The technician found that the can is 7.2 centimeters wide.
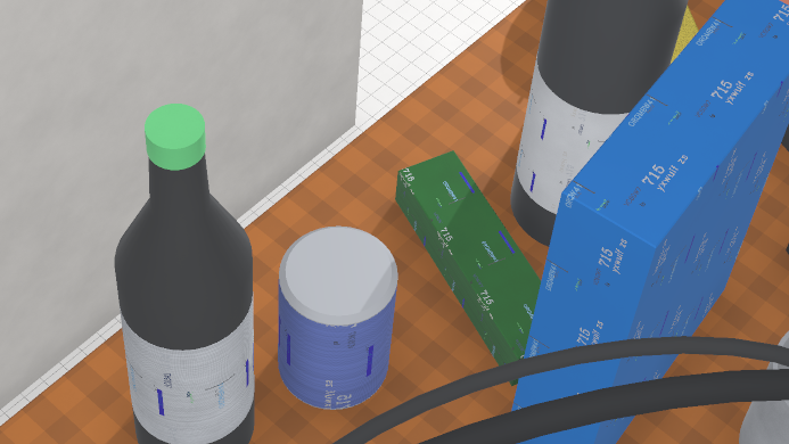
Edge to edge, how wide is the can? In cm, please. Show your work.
True size = 7.2 cm, as given
No estimate is needed, so the answer is 7.2 cm.
